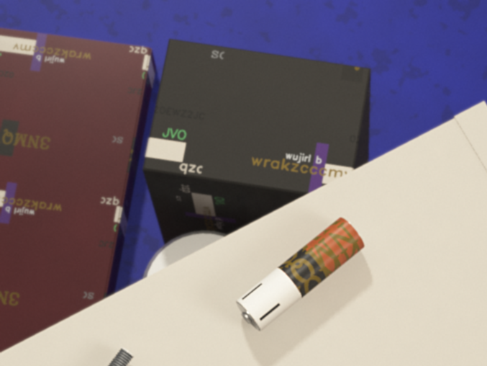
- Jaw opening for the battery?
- 1.4 cm
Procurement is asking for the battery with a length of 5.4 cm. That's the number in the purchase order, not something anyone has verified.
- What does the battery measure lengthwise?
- 5.2 cm
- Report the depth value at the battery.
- 71.8 cm
